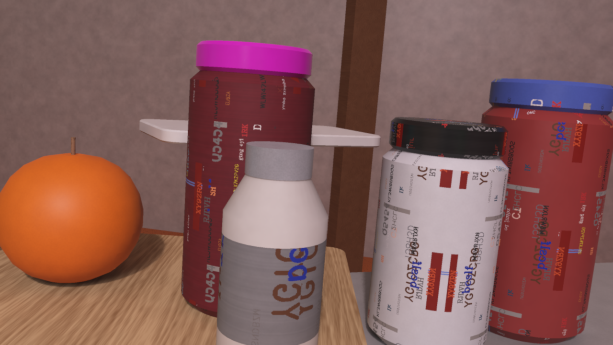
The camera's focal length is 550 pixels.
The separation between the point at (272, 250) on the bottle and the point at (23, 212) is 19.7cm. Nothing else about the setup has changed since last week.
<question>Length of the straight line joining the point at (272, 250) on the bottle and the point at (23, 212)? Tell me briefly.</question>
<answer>I get 19.7cm.</answer>
